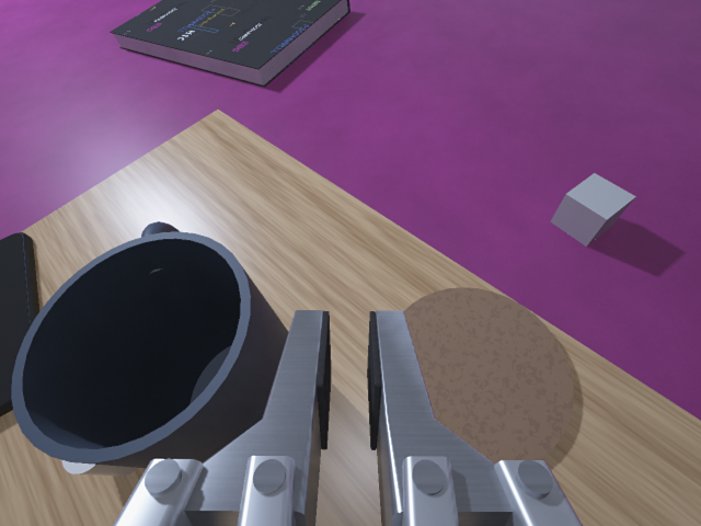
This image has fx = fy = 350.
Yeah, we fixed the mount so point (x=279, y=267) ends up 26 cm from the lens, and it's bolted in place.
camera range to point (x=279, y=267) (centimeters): 26
